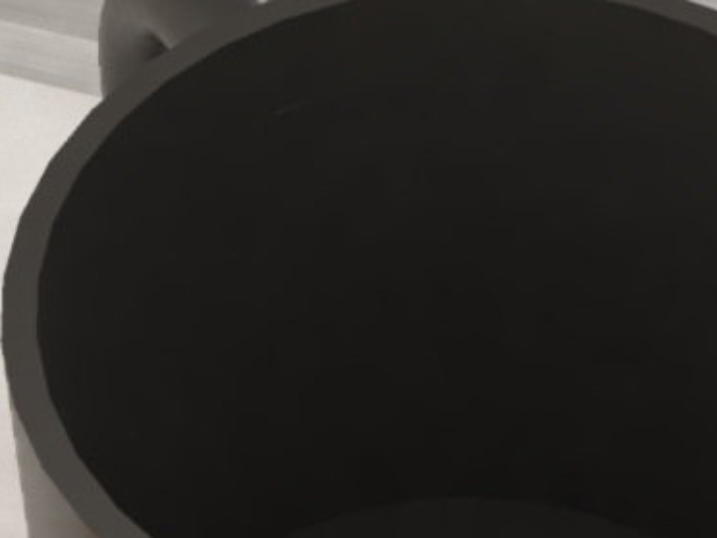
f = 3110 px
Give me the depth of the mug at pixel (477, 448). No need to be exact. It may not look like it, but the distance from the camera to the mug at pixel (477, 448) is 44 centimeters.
That's given as 44 centimeters.

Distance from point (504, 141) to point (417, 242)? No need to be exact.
2 centimeters

